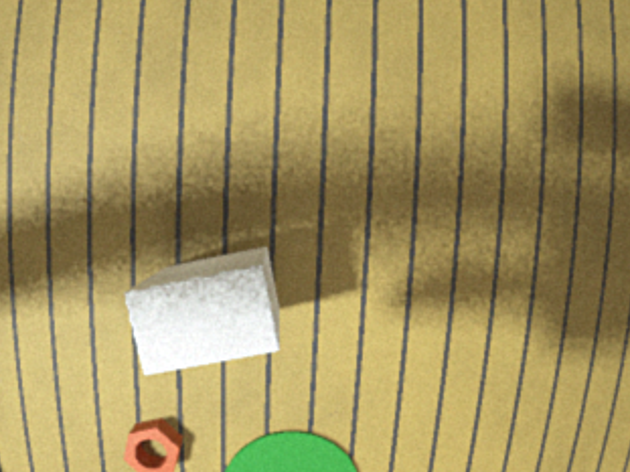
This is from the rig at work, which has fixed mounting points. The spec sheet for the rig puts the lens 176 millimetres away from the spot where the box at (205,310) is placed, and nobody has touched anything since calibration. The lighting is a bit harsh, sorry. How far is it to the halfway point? 88 millimetres
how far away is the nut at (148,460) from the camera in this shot 244 millimetres
